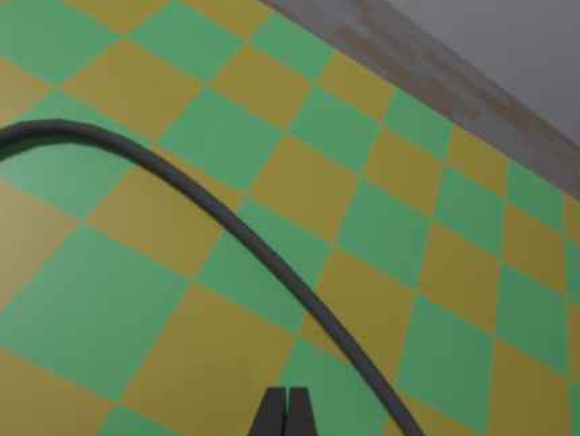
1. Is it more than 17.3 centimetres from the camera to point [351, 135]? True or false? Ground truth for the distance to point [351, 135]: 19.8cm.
True.
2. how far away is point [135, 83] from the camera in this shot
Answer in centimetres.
16.8
